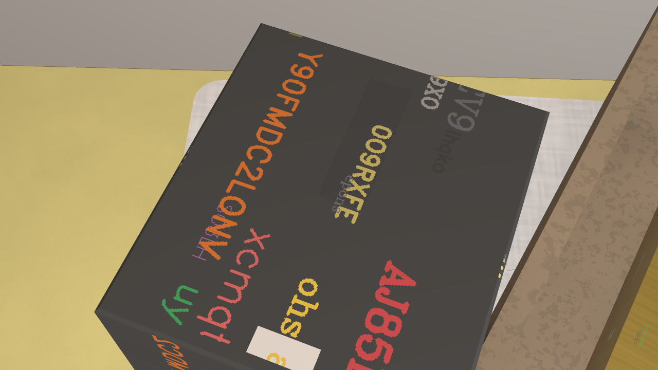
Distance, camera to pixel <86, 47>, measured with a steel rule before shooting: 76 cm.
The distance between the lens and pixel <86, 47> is 76 cm.
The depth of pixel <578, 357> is 34.7 cm.
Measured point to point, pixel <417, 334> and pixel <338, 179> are 3.6 cm apart.
